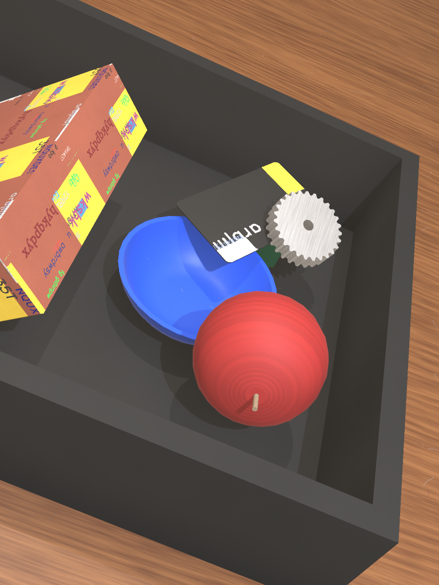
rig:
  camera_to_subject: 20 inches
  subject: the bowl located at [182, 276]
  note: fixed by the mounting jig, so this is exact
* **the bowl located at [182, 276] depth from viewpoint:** 20 inches
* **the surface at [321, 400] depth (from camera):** 19 inches
